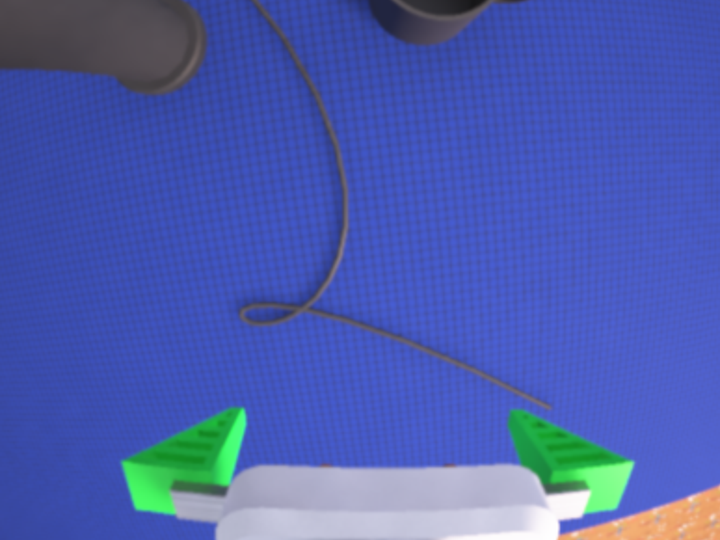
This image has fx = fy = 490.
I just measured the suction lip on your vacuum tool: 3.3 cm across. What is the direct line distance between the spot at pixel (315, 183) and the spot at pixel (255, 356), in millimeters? approx 173mm
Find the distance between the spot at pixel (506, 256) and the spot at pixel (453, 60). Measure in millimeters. 179mm
